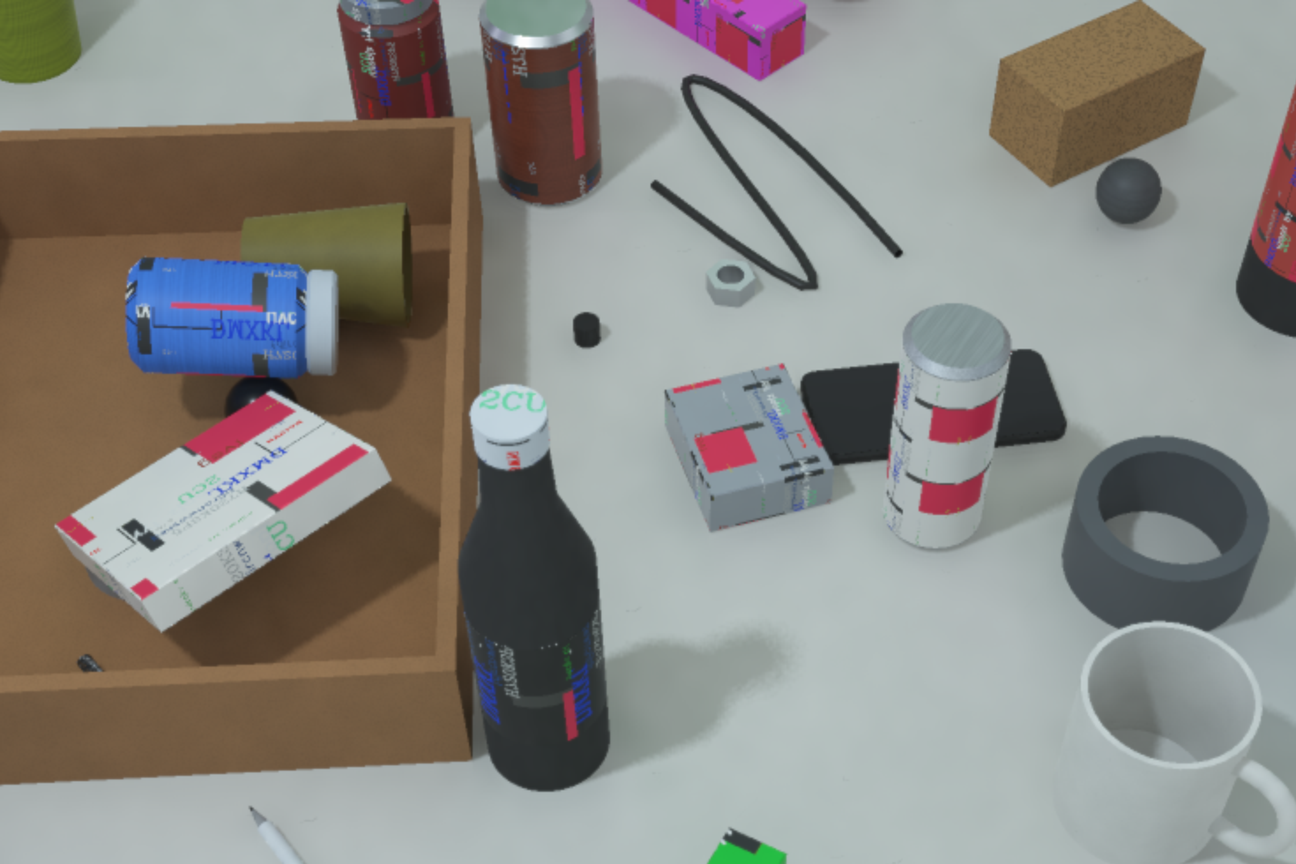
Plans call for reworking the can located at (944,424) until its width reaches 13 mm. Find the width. Somewhere near 51 mm.
